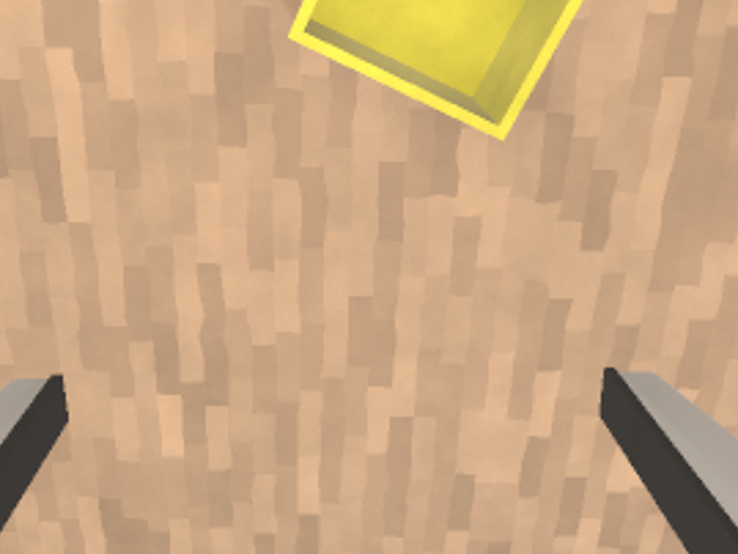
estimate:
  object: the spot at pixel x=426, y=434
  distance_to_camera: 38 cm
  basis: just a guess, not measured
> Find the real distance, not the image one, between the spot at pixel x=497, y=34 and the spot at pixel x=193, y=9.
15.4 cm
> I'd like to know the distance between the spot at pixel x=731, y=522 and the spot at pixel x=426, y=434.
42.5 cm
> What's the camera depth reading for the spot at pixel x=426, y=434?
49.1 cm
